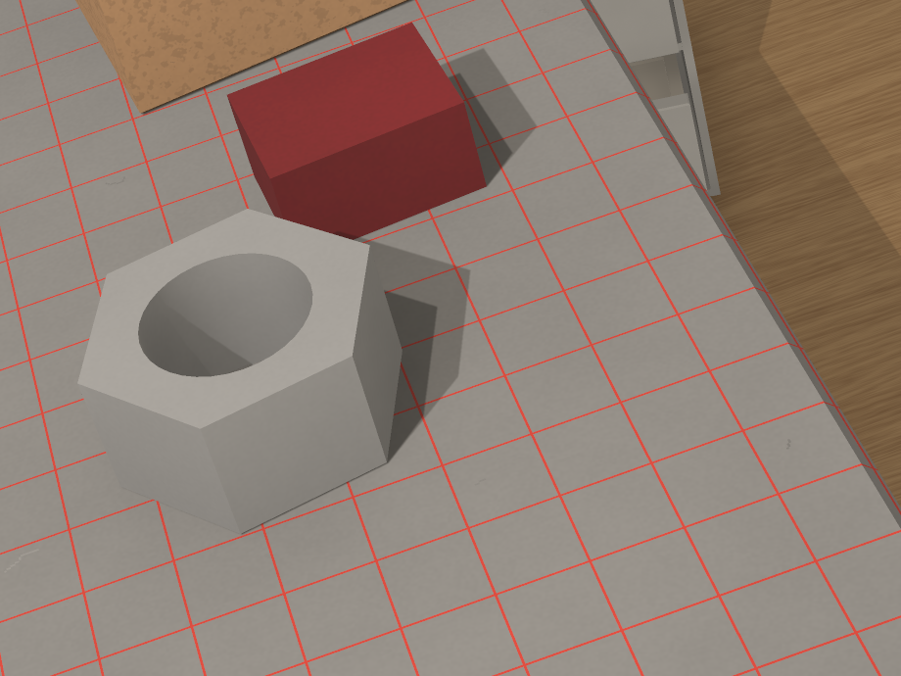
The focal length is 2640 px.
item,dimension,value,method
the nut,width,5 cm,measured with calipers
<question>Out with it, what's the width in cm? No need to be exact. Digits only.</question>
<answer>5</answer>
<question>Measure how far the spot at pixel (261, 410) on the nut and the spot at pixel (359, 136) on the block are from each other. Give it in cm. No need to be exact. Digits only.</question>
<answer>7</answer>
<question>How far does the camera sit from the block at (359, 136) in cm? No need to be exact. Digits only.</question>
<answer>45</answer>
